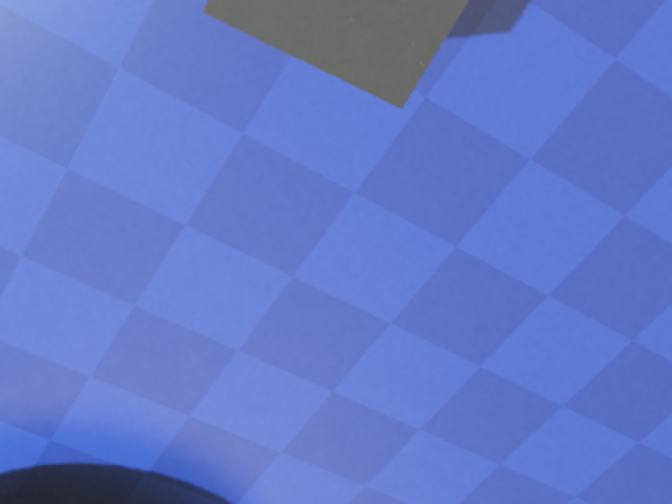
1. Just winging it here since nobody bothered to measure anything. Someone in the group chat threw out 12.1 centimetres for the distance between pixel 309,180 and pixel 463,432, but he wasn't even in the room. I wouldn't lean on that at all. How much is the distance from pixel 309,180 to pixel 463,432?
I get 15.1 centimetres.
